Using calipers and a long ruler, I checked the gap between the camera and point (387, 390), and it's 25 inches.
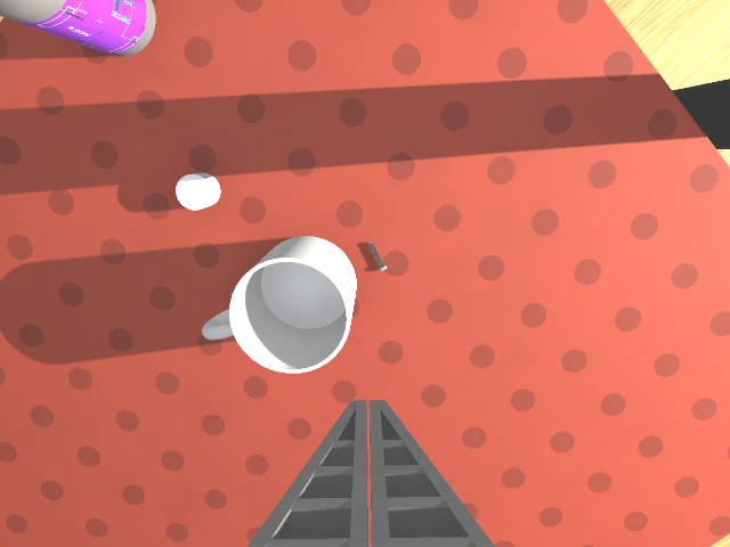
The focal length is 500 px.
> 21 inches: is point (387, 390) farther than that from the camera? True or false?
True.
